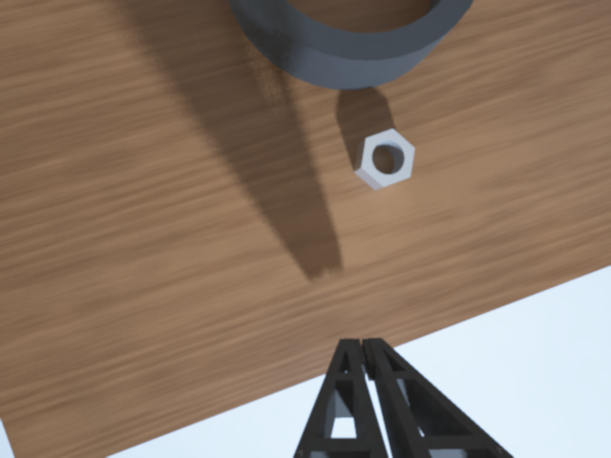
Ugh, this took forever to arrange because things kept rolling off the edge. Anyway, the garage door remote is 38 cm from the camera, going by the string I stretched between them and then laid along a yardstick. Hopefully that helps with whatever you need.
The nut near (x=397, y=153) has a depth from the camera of 13.4 cm.
